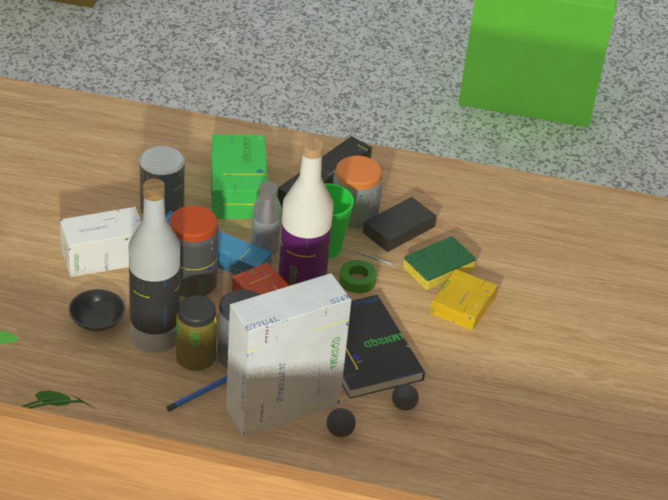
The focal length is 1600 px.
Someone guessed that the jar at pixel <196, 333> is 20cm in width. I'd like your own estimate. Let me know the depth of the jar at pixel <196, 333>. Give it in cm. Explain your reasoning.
Physical span ~ 5.9 cm
Opposite edges: (176, 333), (216, 333)
Span in the image = 216 - 176 = 40 px
Distance from the camera = focal length * physical span / span in the image = 1600 * 5.9 / 40 = 236.0 cm
